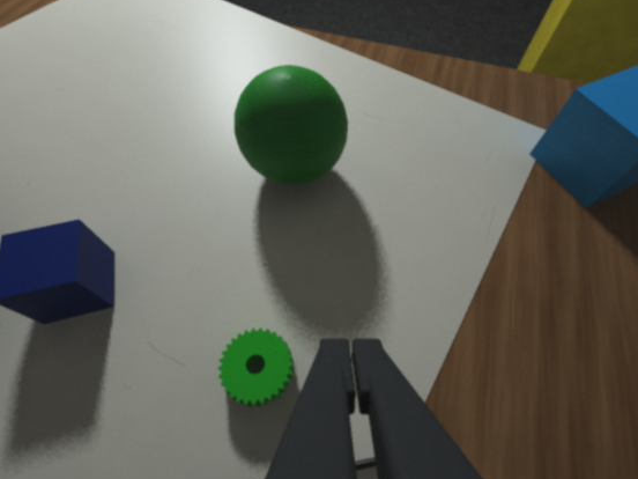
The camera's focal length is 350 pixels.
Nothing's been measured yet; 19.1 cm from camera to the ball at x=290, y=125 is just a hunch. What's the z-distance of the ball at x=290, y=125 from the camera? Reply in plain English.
Its depth is about 17.8 cm.
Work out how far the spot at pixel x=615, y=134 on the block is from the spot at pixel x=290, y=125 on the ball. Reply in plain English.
Looks like 17.9 cm.
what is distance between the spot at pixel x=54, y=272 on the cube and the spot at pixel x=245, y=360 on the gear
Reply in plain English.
Close to 9.4 cm.
